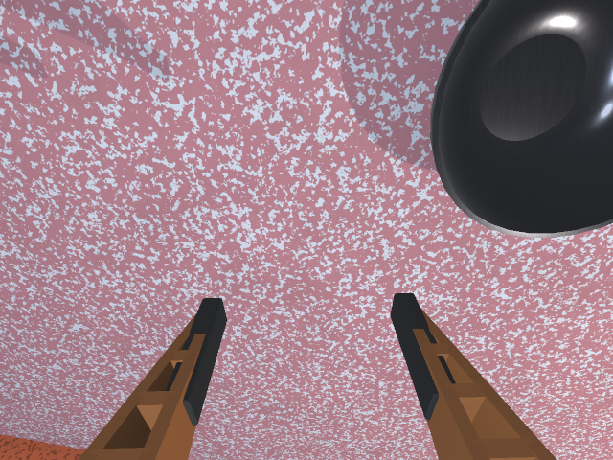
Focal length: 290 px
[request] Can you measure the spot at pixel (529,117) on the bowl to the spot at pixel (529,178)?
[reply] Roughly 1.5 inches
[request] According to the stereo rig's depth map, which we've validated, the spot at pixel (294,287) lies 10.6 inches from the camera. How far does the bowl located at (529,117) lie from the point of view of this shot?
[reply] Roughly 7.2 inches
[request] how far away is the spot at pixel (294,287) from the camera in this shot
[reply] 10.6 inches
